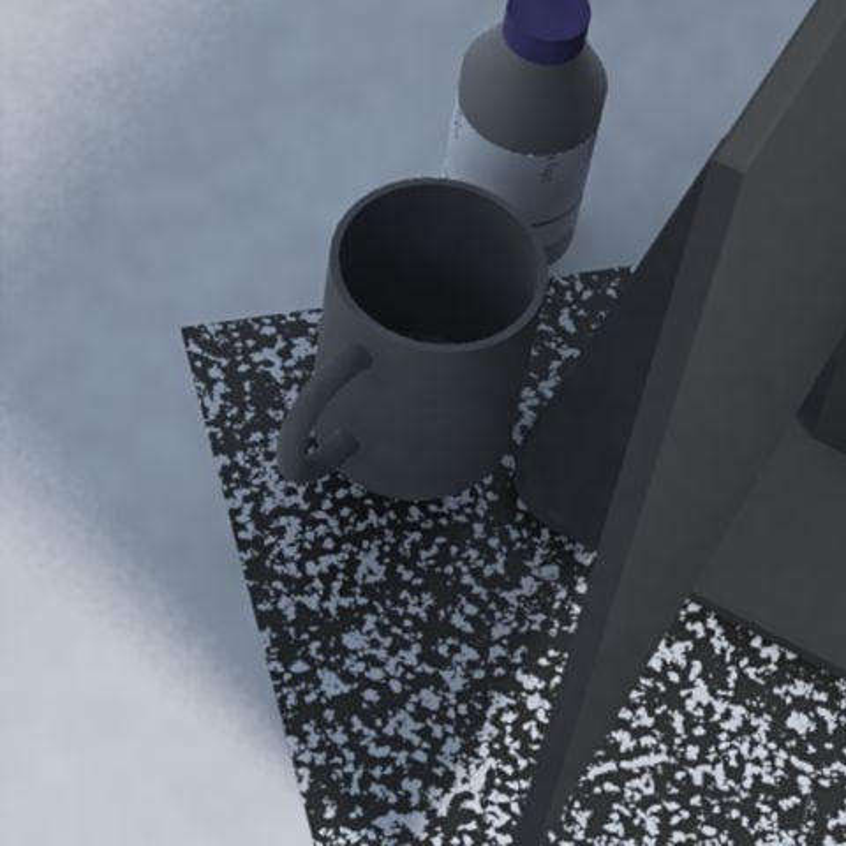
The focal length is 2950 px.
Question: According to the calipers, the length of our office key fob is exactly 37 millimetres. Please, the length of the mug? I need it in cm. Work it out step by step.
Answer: Distance: about 103.3 cm
Endpoints: (380, 491), (464, 182)
Apparent size = sqrt((464 - 380)^2 + (491 - 182)^2) = 320 px
Physical size = distance * apparent size / focal length = 103.3 * 320 / 2950 = 11.2 cm
